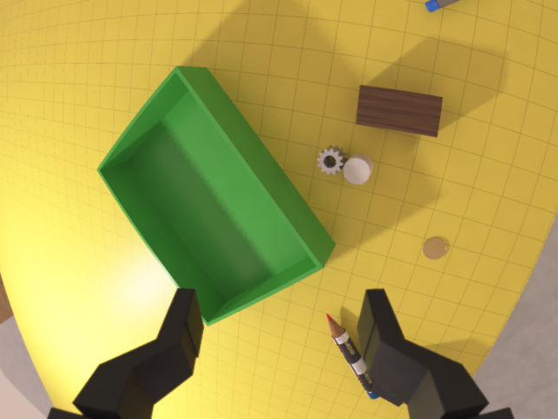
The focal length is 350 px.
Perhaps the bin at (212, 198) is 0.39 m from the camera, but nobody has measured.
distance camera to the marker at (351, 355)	0.384 m.
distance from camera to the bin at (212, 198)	0.4 m.
